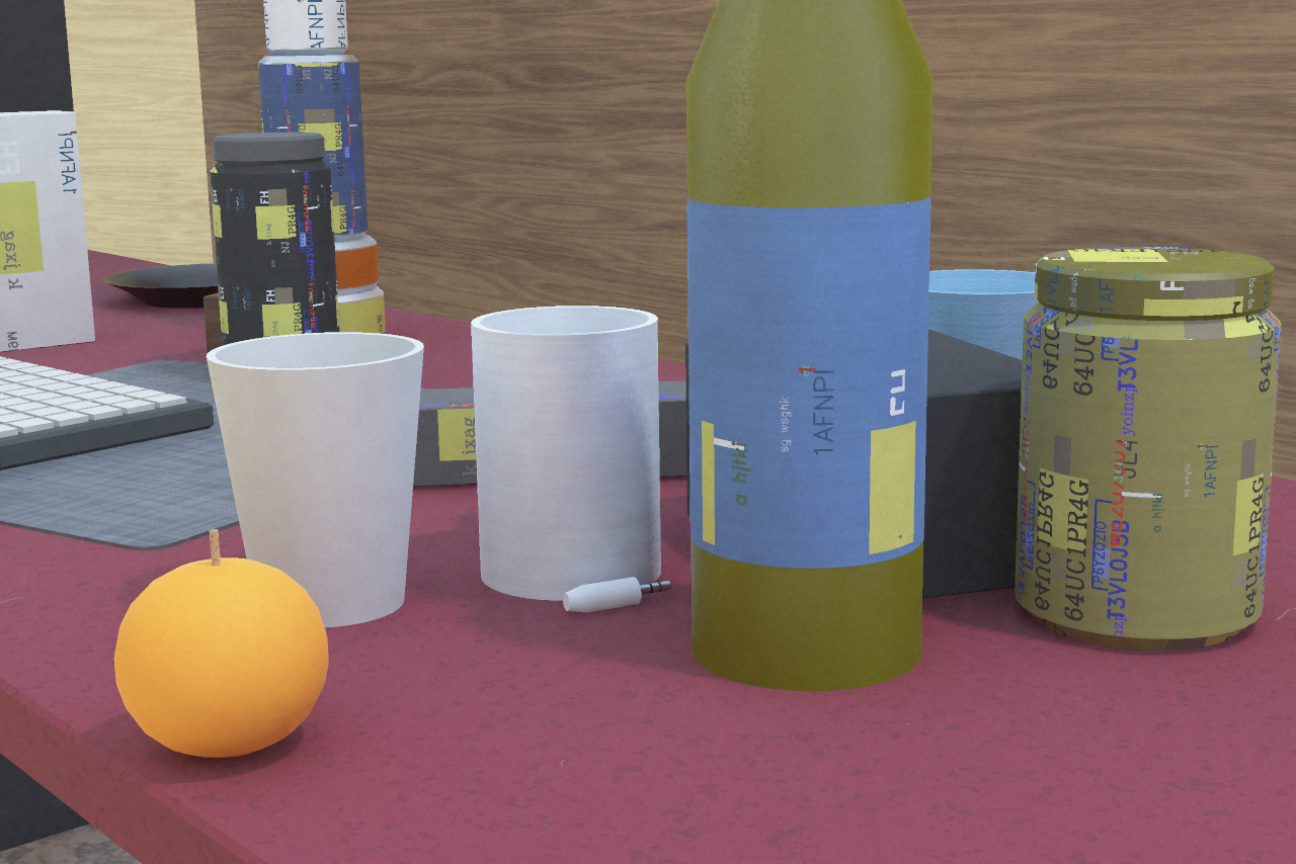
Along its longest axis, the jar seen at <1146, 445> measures 13.6 cm.
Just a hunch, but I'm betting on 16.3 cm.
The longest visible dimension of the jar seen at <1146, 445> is 13.6 cm.
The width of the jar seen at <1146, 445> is 8 cm.
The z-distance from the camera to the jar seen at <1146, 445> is 55 cm.
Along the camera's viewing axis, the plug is 61.4 cm out.
